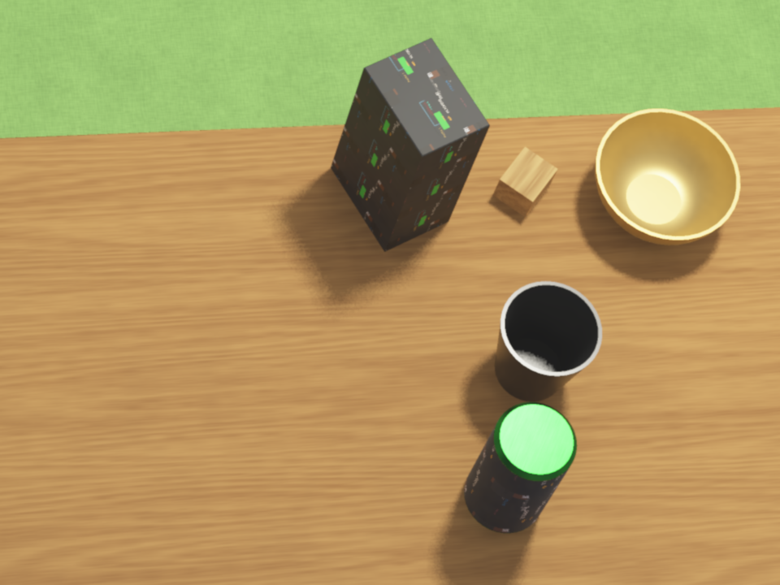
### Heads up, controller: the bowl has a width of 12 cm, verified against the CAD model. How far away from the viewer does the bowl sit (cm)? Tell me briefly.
That's 228 cm.

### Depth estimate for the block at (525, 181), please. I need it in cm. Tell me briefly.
223 cm from the camera.

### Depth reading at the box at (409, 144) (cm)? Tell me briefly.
207 cm from the camera.

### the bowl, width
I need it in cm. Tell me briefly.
According to the information above, 12 cm.

